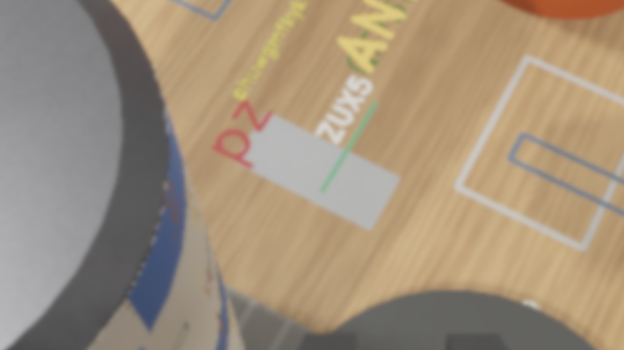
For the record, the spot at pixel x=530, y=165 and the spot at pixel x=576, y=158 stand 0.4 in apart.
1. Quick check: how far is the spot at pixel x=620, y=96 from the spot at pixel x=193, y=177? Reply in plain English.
It comes to 3.7 in.
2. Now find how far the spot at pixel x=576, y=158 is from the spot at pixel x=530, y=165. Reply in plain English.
According to the information above, 0.4 in.
